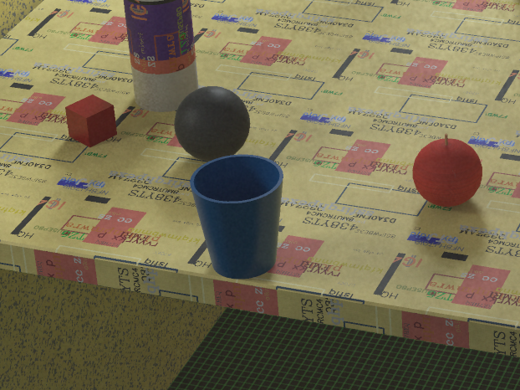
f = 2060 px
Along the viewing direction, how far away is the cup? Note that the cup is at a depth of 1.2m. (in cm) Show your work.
Distance = 120.0 cm (from the question)
Answer: 120.0 cm
